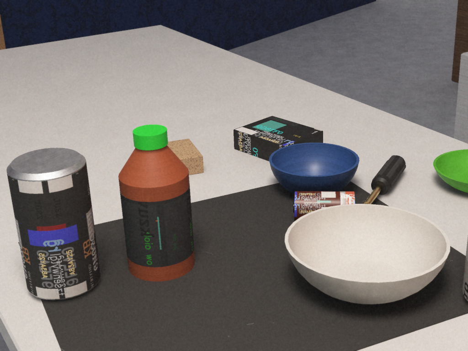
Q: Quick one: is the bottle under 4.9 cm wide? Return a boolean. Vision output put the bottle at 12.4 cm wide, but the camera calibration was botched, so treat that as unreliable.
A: False
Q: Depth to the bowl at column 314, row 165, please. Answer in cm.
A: Around 86.7 cm
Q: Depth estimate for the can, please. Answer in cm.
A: Around 61.4 cm
